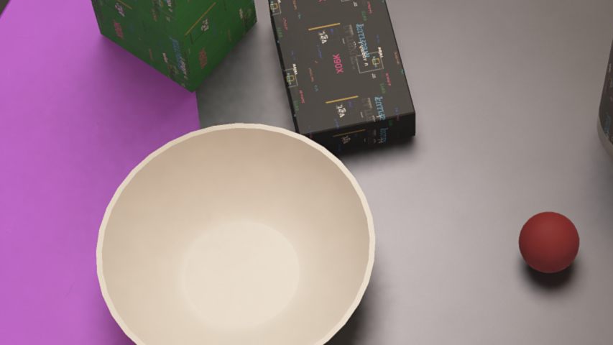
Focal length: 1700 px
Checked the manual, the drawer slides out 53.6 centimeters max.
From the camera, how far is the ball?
Roughly 94.9 centimeters.
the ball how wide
Roughly 3.3 centimeters.
